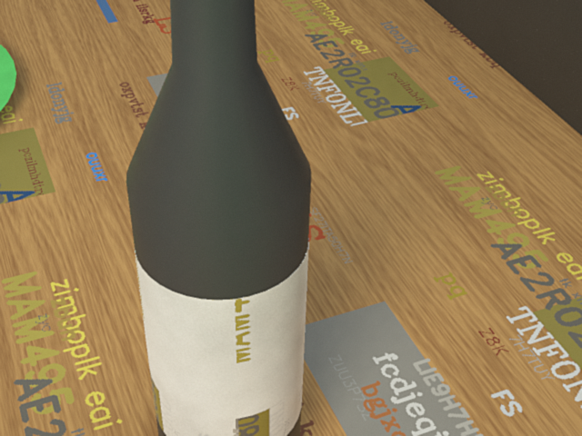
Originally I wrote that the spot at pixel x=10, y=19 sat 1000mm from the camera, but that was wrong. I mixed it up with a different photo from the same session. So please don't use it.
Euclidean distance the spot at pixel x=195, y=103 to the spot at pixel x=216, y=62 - 18mm.
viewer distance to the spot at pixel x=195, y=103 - 317mm.
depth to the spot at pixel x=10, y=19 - 852mm.
